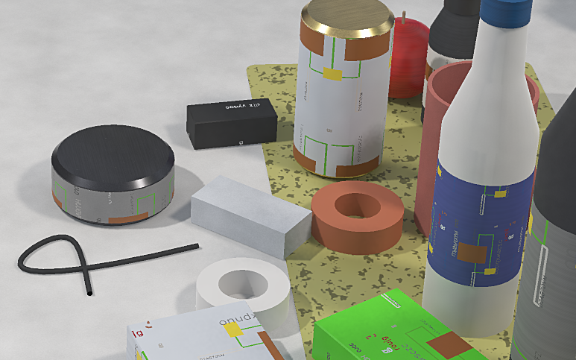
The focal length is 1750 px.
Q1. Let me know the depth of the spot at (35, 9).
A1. 146.8 cm

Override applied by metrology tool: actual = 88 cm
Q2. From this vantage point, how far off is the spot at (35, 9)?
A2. 88 cm

